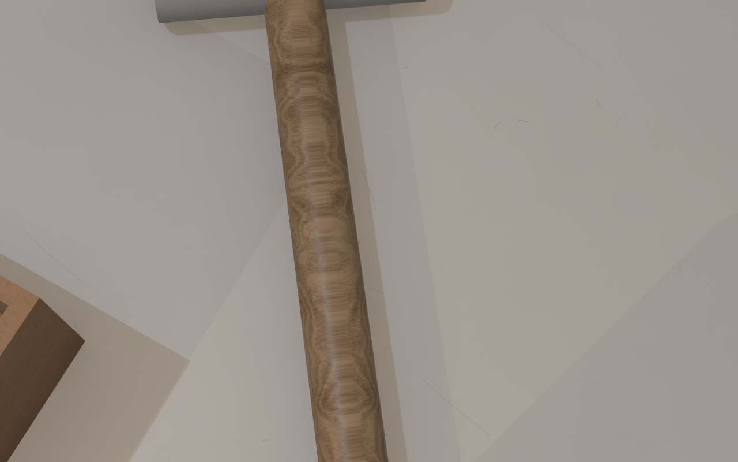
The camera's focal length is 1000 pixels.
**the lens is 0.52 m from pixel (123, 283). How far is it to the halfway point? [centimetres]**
Going by the figure you gave, it's 26 centimetres.

